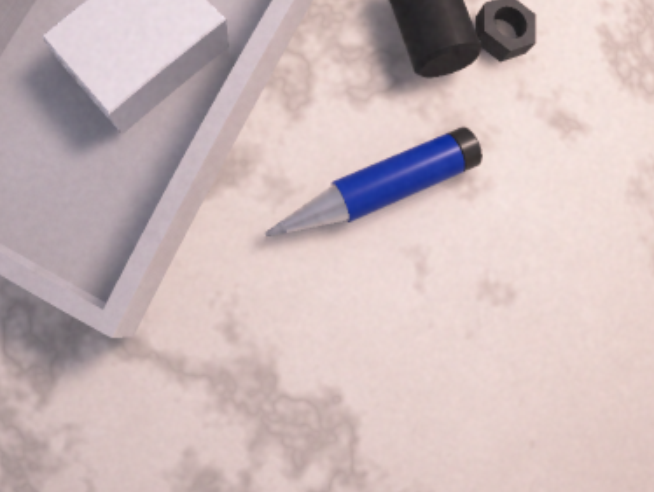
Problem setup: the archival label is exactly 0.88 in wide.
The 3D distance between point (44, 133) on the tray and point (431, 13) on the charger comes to 6.8 in.
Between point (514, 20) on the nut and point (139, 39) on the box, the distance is 6.7 in.
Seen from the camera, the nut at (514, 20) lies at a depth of 11.3 in.
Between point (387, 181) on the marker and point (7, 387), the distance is 7.1 in.
